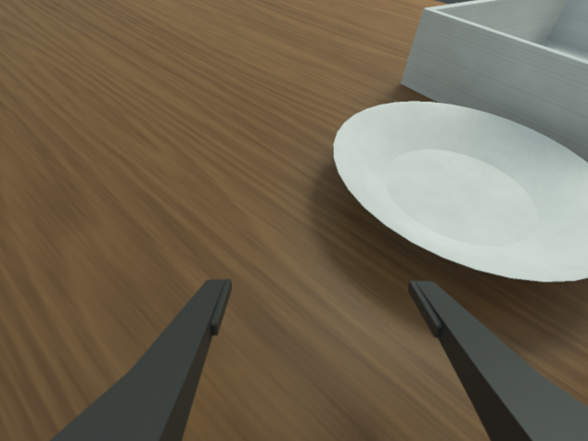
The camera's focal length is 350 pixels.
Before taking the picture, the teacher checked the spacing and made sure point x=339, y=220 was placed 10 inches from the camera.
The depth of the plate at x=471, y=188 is 11 inches.
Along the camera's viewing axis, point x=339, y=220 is 10 inches out.
